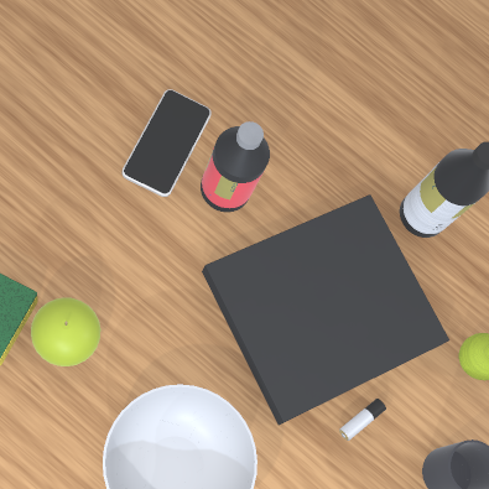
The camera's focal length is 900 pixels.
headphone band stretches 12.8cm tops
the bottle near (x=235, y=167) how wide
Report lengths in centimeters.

Looks like 6.2cm.

